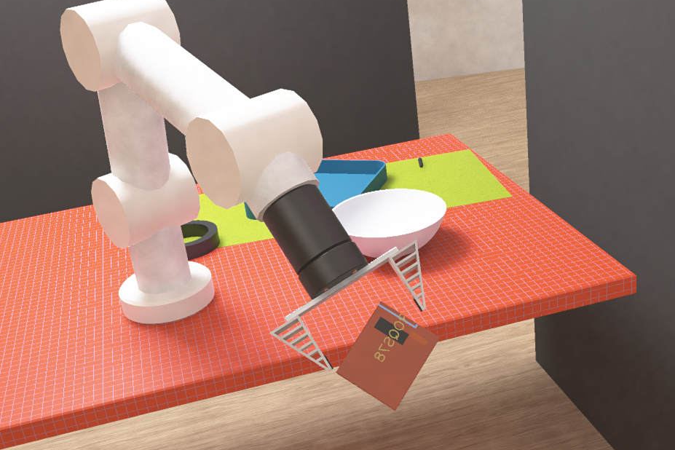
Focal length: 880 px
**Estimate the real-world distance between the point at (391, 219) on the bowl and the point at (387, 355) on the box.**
53.7 centimetres

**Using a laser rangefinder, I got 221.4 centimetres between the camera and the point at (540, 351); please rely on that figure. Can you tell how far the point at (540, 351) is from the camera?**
221.4 centimetres

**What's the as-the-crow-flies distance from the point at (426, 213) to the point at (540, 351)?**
88.9 centimetres

